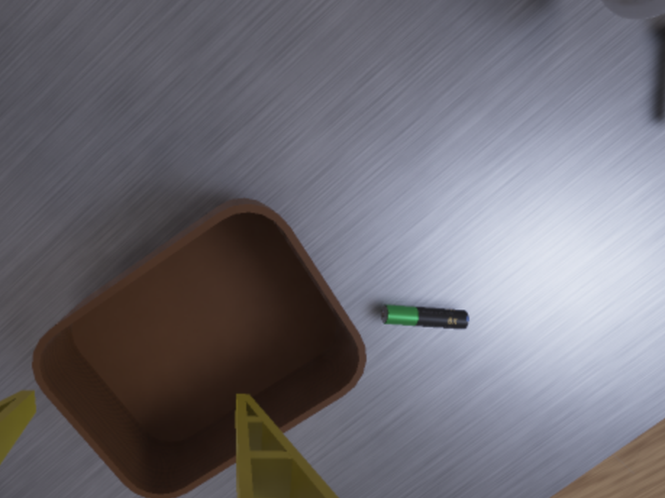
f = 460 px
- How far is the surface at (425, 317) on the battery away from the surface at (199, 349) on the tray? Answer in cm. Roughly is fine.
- Roughly 12 cm
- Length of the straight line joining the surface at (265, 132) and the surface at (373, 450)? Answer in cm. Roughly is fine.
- Roughly 19 cm
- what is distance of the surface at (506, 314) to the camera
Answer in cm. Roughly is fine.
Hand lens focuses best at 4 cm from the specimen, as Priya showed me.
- Roughly 27 cm
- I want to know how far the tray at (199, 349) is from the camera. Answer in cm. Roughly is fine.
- Roughly 23 cm
